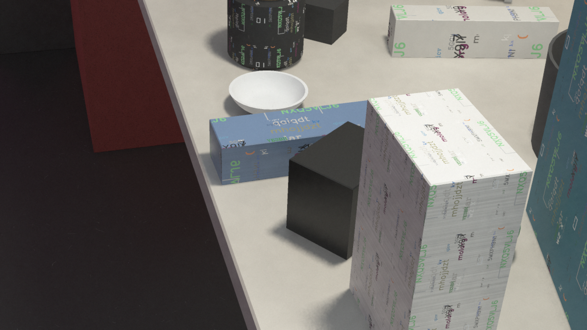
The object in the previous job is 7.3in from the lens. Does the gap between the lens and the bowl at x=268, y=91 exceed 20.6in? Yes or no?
yes
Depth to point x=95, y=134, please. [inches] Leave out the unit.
93.8
